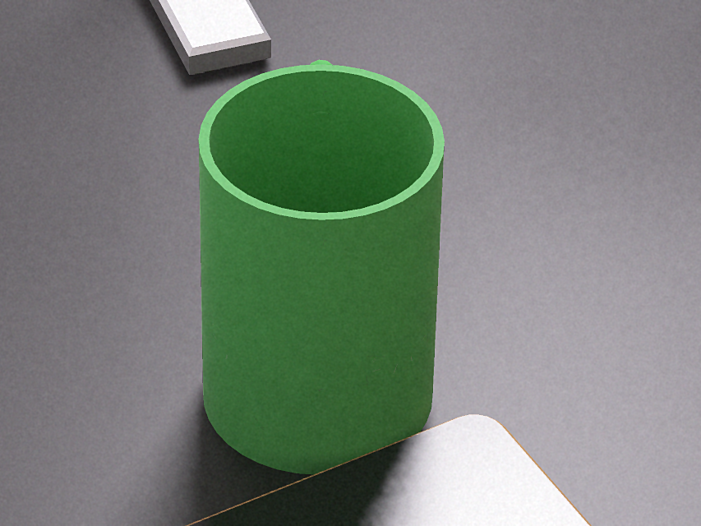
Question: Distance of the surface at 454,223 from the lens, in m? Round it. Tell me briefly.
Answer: It's about 1.09 m away.

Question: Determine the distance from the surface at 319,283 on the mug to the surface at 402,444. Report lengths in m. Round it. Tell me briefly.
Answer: Roughly 0.07 m in a straight line.

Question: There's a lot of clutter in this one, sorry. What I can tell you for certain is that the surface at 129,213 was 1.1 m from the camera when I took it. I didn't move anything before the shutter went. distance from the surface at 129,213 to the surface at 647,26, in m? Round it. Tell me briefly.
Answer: 0.21 m

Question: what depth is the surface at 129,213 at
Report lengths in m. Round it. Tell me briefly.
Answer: The answer is 1.1 m.

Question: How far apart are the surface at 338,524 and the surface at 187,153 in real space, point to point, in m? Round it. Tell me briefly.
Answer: Straight line: 0.19 m.

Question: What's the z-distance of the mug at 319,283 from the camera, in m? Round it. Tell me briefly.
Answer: It's 0.96 m away.

